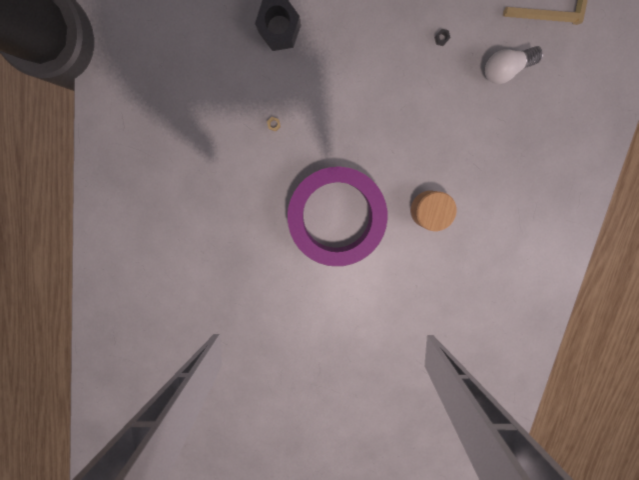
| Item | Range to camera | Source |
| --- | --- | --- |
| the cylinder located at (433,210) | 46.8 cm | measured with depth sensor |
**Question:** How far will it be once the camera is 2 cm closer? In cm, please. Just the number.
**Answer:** 44.8

